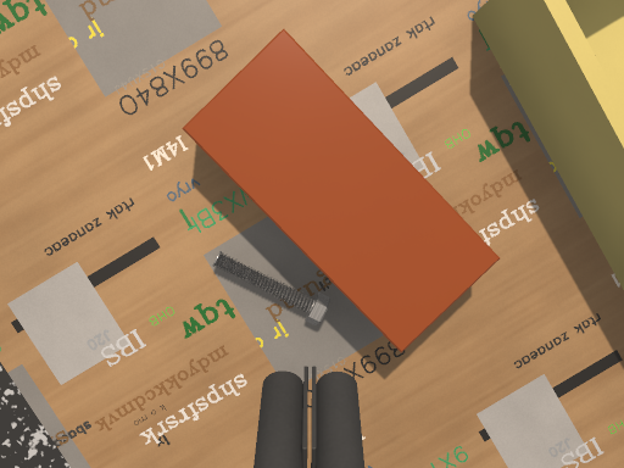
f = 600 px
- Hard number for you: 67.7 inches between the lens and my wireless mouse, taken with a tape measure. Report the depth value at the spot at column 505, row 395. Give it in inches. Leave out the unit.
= 11.1
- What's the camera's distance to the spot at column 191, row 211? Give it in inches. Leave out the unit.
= 10.6
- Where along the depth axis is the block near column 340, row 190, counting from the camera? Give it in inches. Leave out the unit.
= 9.2
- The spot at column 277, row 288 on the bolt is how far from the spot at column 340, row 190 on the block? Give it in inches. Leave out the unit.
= 2.3
